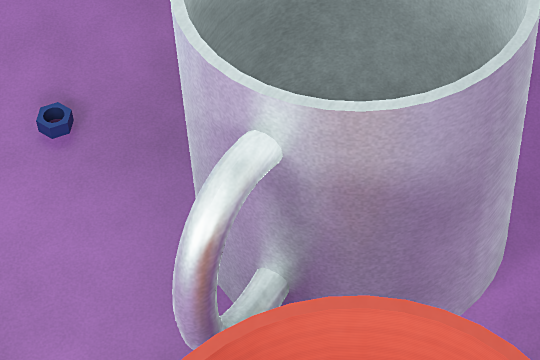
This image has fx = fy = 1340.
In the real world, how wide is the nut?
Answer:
Width-wise, the nut comes in at 1.1cm.
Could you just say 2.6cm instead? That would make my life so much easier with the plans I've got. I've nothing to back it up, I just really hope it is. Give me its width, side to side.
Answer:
In reality, the nut is 1.1cm wide.
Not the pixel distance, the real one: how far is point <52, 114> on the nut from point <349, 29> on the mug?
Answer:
As the crow flies, point <52, 114> on the nut to point <349, 29> on the mug is 9.7cm.
